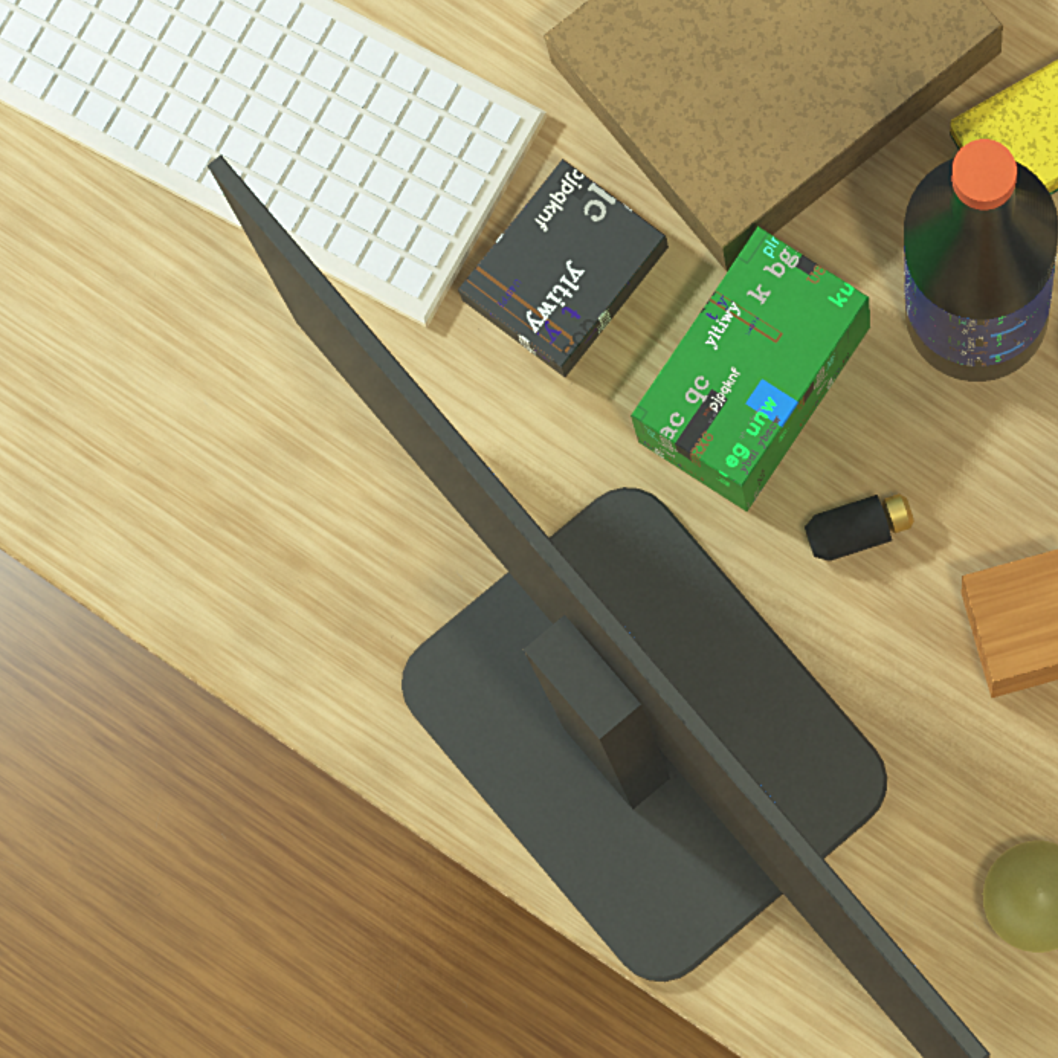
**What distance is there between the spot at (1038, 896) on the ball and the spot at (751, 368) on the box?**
~0.31 m

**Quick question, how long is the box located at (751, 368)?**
~0.13 m

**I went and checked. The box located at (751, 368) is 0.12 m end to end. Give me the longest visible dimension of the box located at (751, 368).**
0.12 m

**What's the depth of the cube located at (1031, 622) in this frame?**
~2.4 m

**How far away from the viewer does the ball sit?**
~2.38 m

